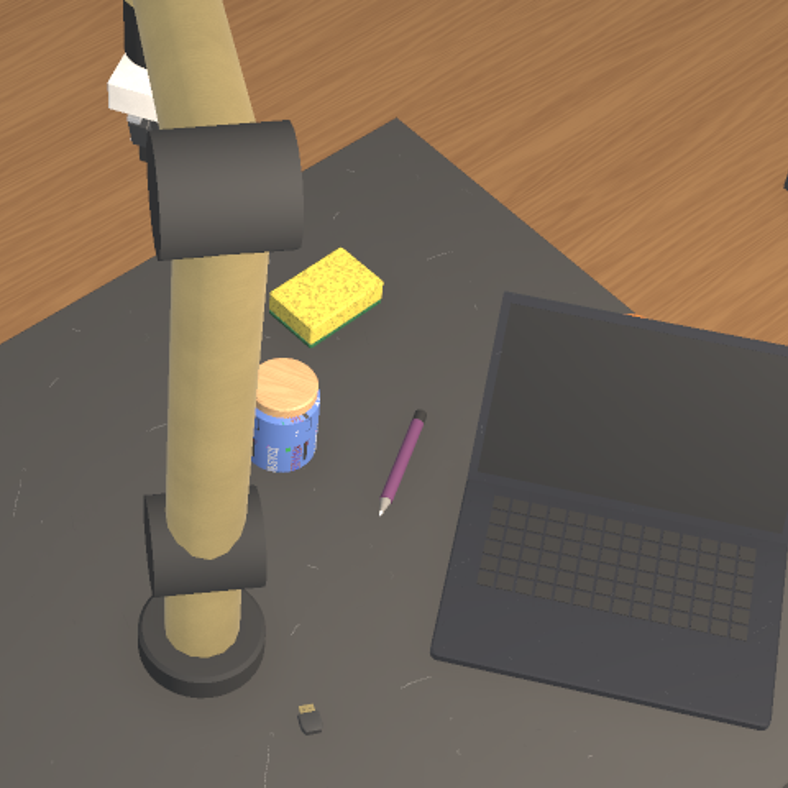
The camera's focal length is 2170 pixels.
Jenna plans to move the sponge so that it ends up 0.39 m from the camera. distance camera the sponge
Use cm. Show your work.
True size ~ 11.2 cm
Opposite edges: (284, 324), (367, 269)
Size in the image = sqrt((367 - 284)**2 + (324 - 269)**2) = 100 px
Depth = focal length * true size / size in the image = 2170 * 11.2 / 100 = 243.0 cm
